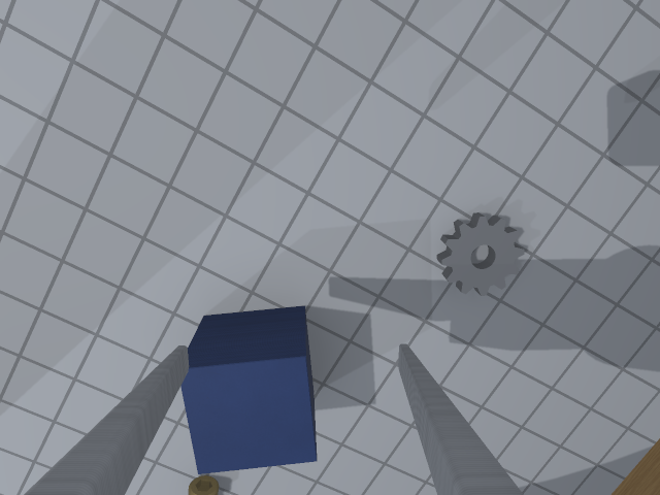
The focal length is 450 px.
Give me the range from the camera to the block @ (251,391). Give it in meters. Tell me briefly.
Approximately 0.213 m.
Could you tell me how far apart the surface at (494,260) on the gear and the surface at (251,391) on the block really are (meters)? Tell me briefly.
0.149 m
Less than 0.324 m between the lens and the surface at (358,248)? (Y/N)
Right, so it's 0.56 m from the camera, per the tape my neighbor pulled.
N
